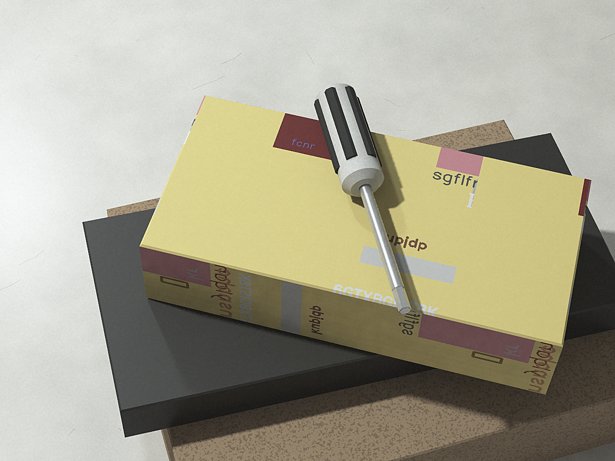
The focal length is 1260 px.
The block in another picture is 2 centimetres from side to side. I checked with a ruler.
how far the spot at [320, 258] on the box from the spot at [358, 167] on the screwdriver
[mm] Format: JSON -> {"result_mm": 40}
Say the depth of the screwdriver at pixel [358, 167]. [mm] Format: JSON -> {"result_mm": 508}
